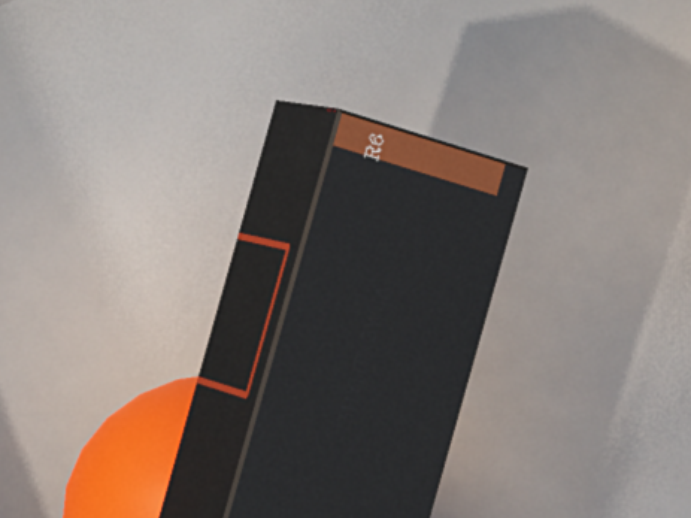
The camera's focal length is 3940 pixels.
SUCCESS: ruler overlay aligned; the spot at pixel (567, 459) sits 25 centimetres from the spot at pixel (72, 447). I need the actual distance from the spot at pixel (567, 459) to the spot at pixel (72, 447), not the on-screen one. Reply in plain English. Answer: Between the spot at pixel (567, 459) and the spot at pixel (72, 447), the distance is 25 centimetres.
